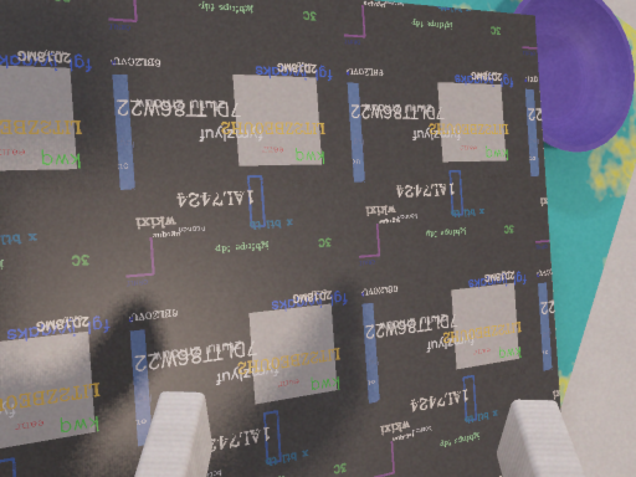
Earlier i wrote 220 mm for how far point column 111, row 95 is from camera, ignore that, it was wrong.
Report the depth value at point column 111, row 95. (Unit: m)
0.177 m
